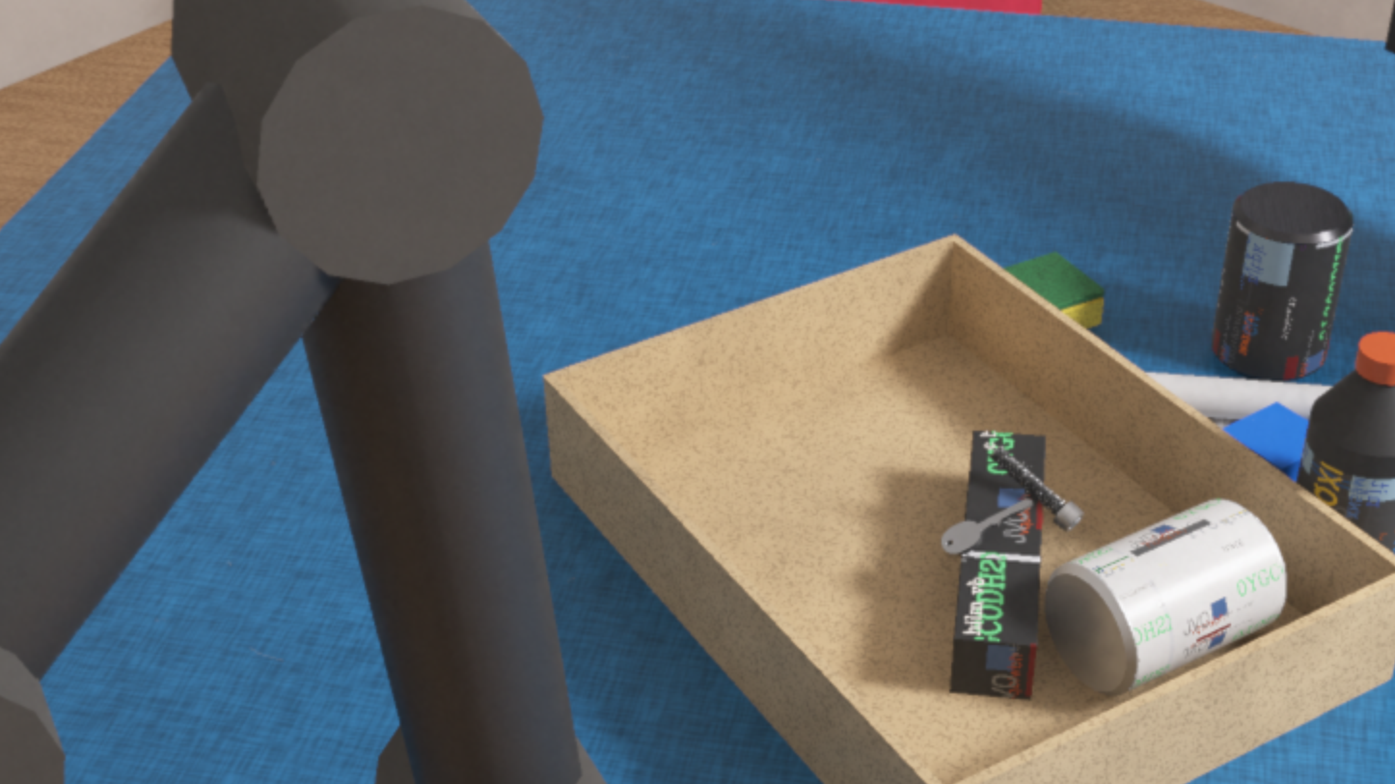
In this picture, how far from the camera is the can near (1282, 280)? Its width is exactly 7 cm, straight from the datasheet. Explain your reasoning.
Physical span = 7.0 cm (as stated)
Edges: (1221, 271), (1337, 291)
Span in pixels = sqrt((1337 - 1221)^2 + (291 - 271)^2) = 118 px
Focal length: about 1990 px
Depth = focal length * physical span / span in pixels = 1990 * 7.0 / 118 = 118.1 cm
